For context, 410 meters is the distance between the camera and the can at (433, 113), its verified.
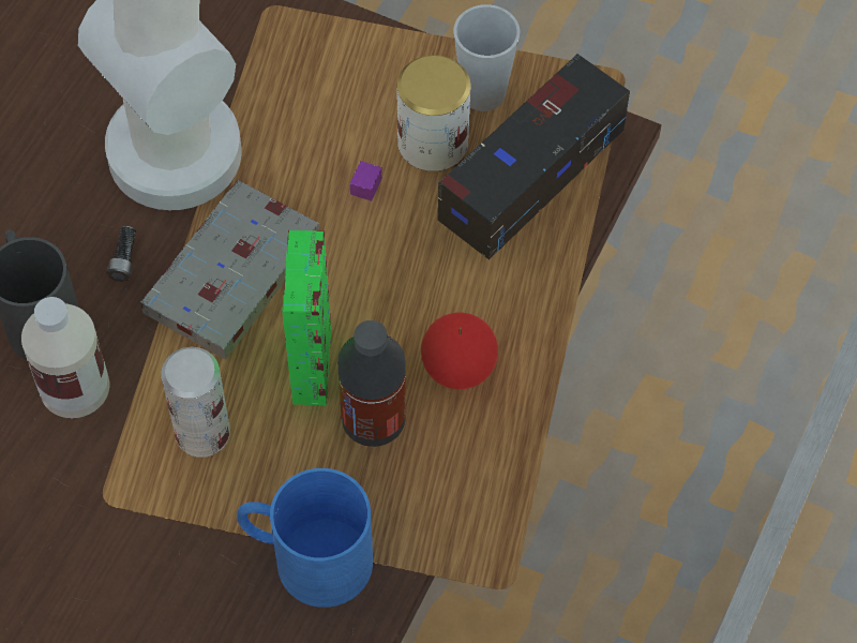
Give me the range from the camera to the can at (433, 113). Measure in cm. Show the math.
410 meters can't be right, so I'll go by the picture.
True size ≈ 12.4 cm
Edges: (433, 55), (433, 170)
Size in pixels = 170 - 55 = 115 px
Focal length ≈ 2010 px
Distance = focal length * true size / size in pixels = 2010 * 12.4 / 115 = 216.7 cm
